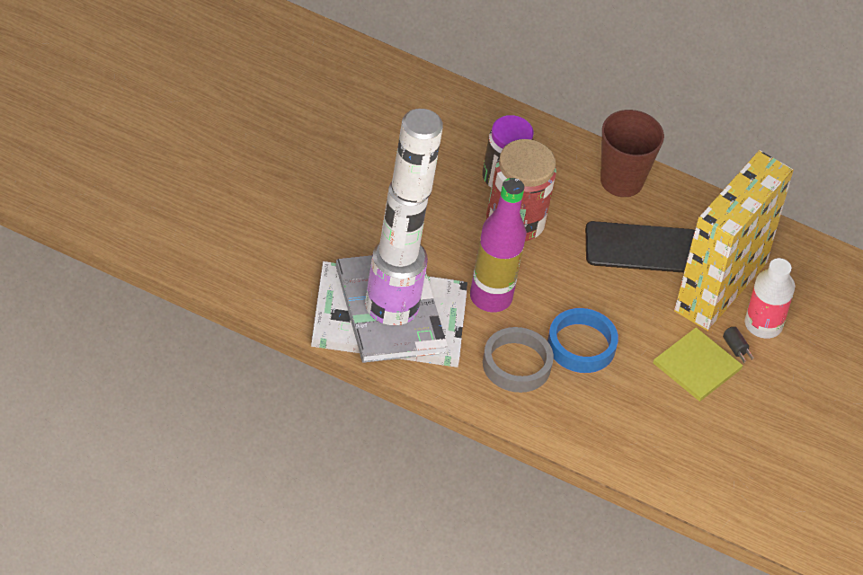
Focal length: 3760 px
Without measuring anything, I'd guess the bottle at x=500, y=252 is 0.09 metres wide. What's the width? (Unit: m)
0.06 metres
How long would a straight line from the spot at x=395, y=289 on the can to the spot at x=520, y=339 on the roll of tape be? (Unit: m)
0.21 metres
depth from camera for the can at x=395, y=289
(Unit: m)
5.03 metres
